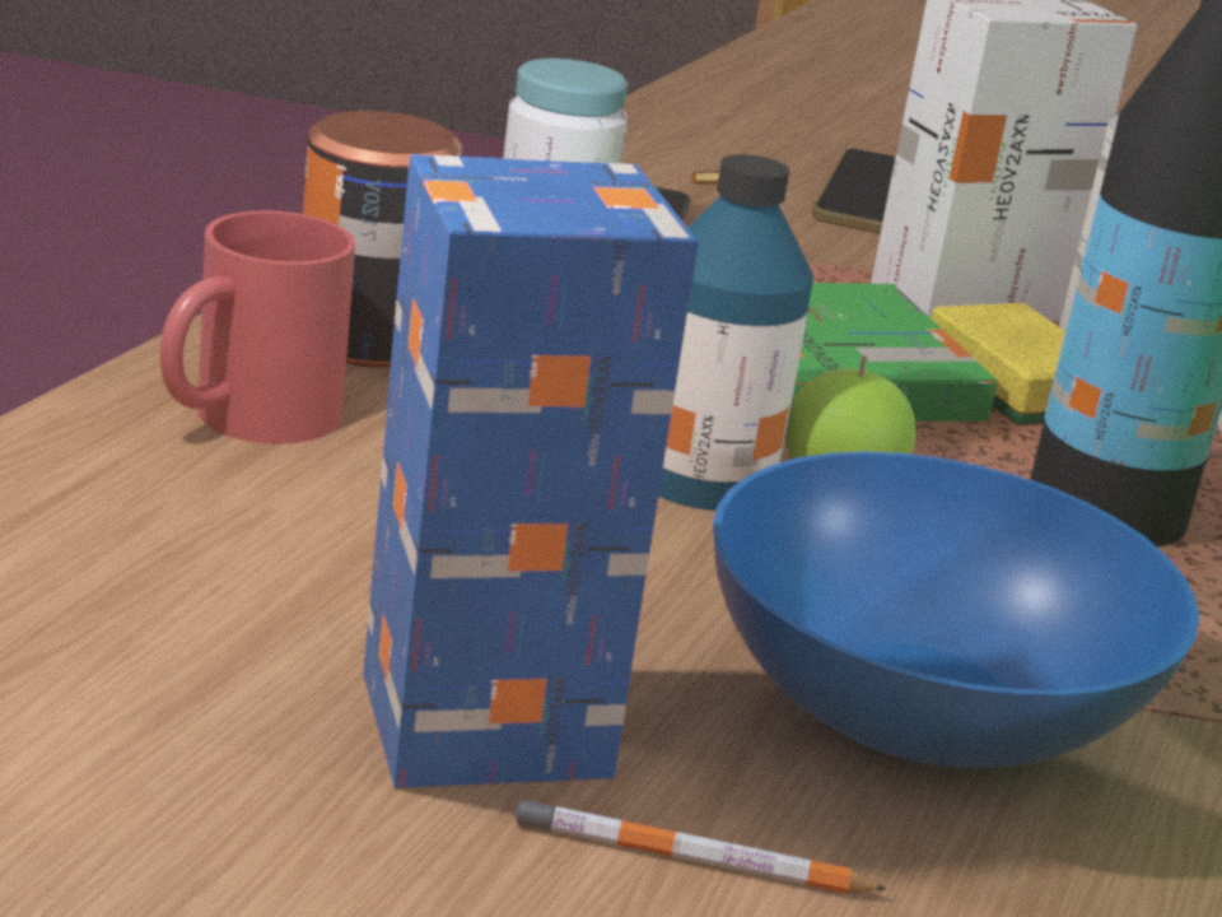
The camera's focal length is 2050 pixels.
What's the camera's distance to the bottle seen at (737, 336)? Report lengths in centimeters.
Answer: Maybe 88.3 cm.
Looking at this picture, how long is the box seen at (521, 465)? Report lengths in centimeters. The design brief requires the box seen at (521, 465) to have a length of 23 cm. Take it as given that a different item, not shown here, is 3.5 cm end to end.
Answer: Approximately 21.3 cm.
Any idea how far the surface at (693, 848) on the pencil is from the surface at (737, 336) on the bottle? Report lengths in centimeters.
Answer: Straight line: 27.3 cm.
